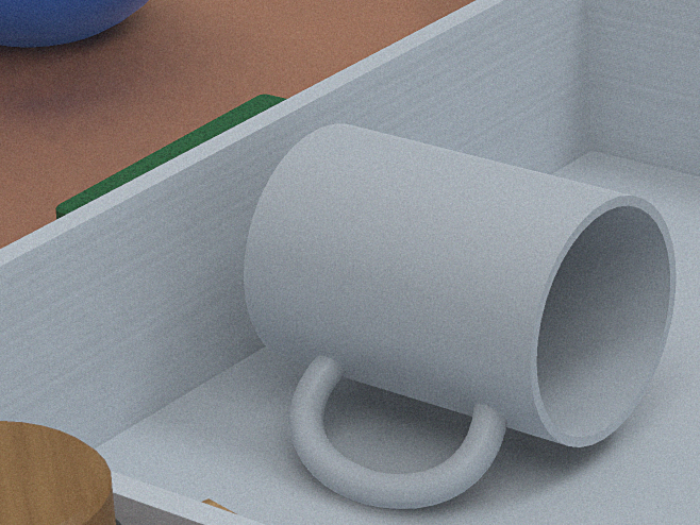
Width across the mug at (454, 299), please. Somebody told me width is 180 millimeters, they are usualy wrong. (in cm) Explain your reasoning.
Distance from the camera ~ 96.8 cm
Edge pixels: (244, 286), (647, 387)
Apparent size = sqrt((647 - 244)**2 + (387 - 286)**2) = 415 px
Focal length ~ 3340 px
True size = distance from the camera * apparent size / focal length = 96.8 * 415 / 3340 = 12.0 cm
